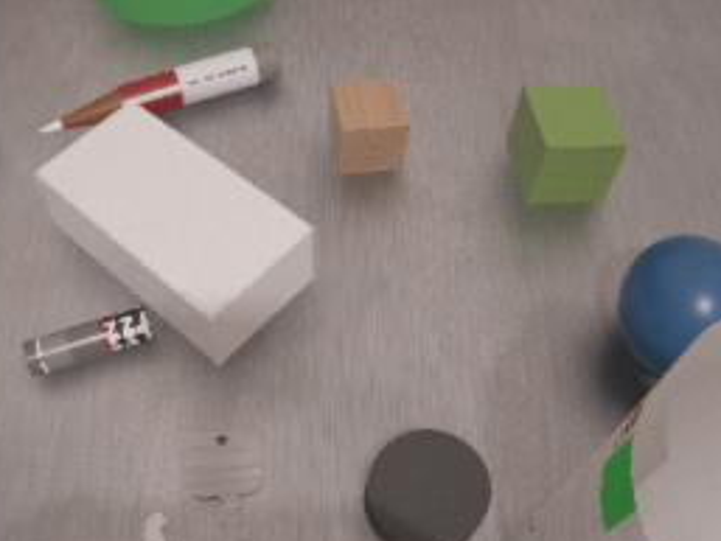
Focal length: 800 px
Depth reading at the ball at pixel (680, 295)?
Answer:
27 cm.
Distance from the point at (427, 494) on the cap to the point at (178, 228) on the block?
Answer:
13.1 cm.
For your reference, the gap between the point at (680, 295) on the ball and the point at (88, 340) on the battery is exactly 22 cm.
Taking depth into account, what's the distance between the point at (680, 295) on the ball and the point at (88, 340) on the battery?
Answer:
22 cm.
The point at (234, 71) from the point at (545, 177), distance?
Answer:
15.3 cm.
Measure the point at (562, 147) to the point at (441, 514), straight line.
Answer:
16 cm.
